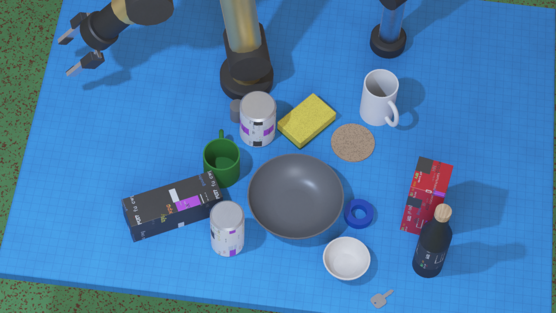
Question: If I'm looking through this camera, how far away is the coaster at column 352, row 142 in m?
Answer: 2.64

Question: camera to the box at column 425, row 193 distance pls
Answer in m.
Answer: 2.4

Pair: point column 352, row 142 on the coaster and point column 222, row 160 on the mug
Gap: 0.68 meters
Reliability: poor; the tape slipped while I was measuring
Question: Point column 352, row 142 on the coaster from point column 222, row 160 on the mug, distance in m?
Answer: 0.27

